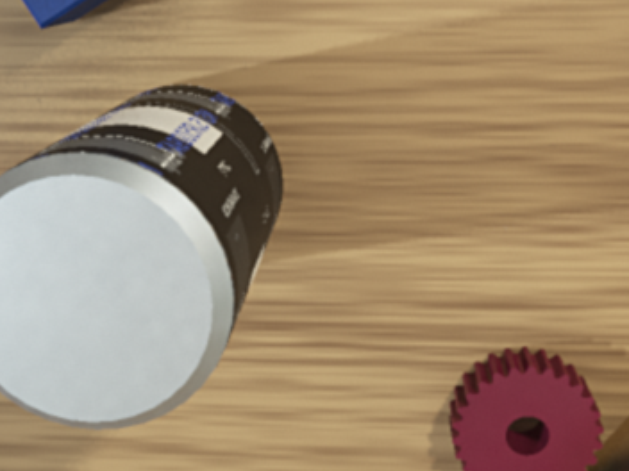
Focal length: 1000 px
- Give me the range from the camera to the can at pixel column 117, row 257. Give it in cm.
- 21.7cm
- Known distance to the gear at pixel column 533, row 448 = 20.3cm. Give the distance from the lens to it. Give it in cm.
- 20.3cm
